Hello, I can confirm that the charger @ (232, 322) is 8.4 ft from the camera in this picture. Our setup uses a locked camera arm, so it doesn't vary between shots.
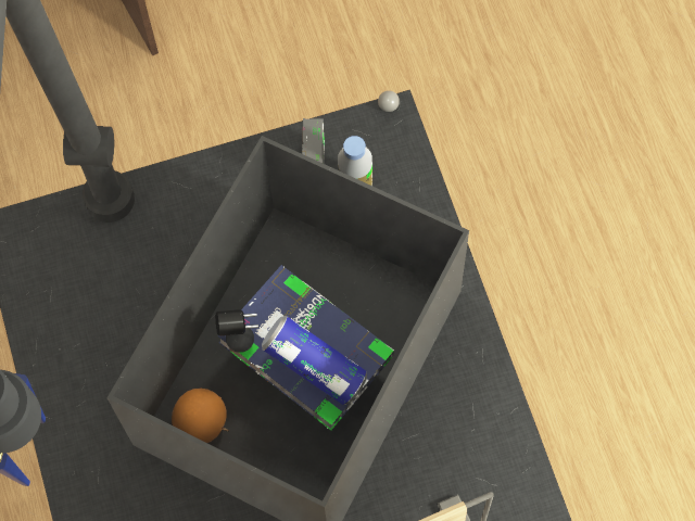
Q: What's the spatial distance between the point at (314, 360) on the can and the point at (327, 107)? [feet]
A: About 5.6 ft
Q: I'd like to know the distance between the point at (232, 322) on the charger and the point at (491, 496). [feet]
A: About 1.9 ft
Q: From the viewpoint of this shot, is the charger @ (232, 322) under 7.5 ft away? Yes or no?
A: No
